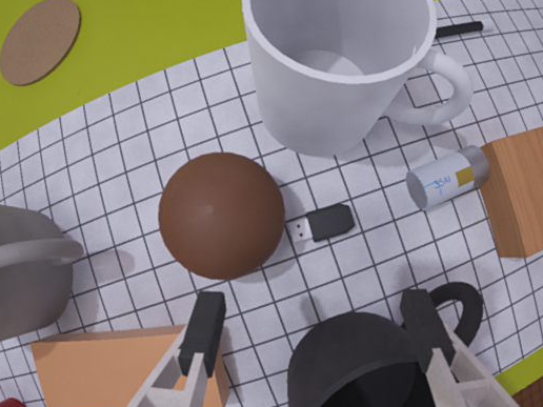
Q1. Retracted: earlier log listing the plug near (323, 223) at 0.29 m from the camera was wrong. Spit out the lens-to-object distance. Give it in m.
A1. 0.211

